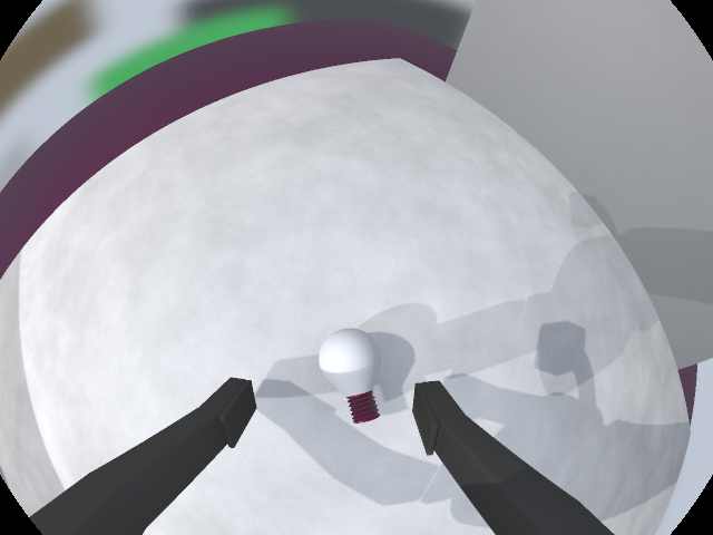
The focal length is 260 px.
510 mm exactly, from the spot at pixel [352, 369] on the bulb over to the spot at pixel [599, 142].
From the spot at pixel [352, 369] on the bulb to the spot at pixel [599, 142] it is 510 mm.
